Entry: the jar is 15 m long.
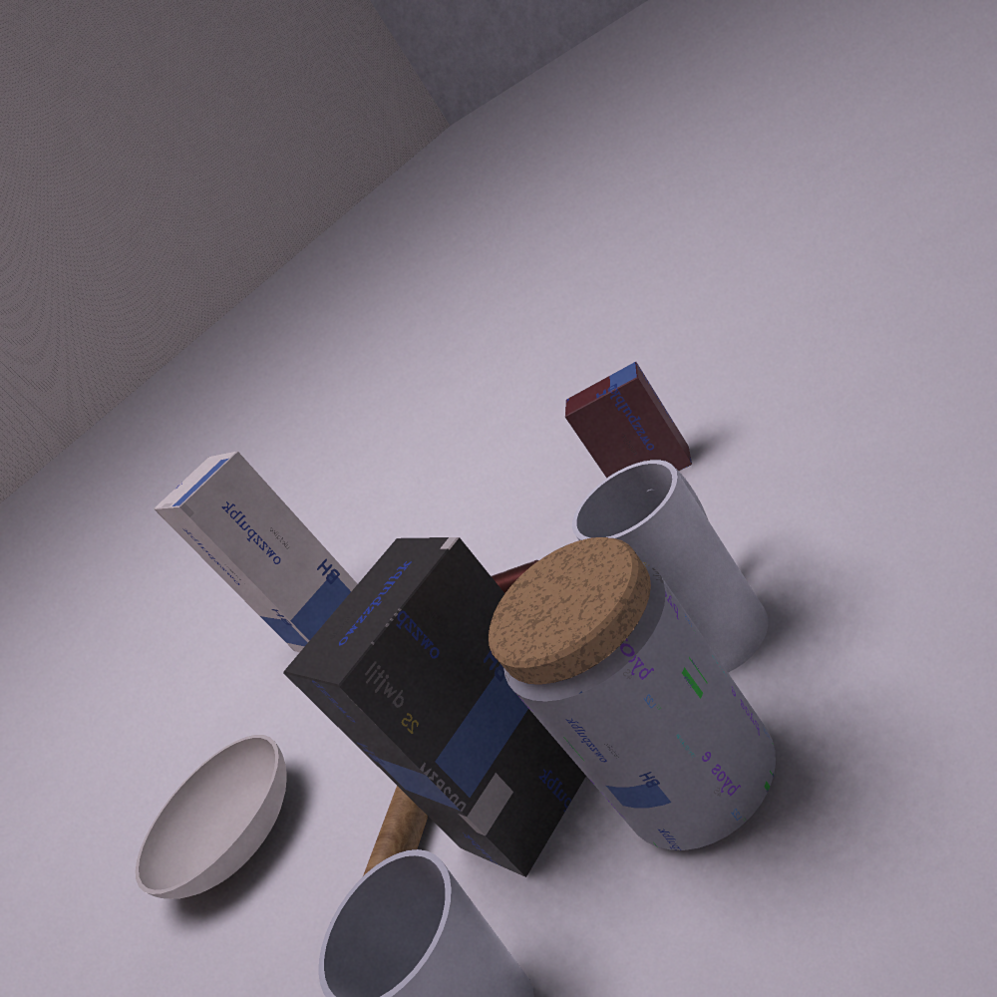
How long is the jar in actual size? That 15 m doesn't fit this picture. I'd estimate 15 cm.
